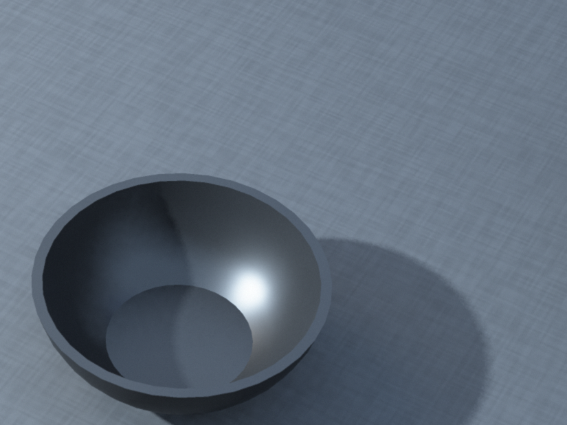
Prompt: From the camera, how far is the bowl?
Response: ~0.549 m

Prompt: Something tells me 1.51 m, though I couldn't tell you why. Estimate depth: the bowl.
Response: ~0.549 m

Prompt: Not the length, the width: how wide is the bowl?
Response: ~0.082 m

